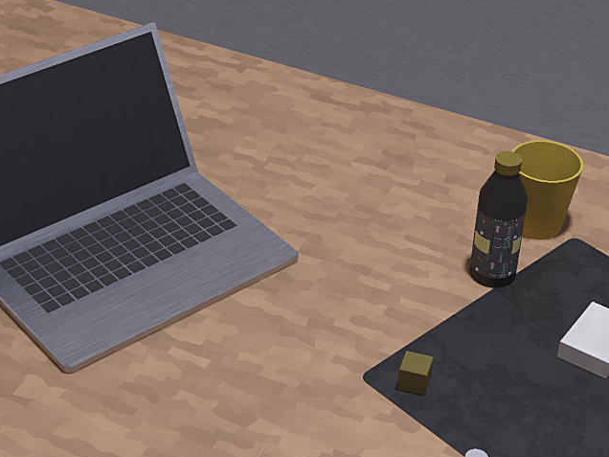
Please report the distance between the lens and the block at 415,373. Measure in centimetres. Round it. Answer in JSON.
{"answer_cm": 140}

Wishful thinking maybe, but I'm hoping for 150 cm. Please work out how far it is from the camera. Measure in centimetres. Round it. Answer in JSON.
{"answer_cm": 140}

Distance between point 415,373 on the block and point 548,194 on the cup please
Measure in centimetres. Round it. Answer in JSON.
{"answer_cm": 32}

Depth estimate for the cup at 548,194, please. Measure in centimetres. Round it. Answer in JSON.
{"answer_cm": 159}

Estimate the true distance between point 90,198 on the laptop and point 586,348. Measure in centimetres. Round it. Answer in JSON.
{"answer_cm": 63}

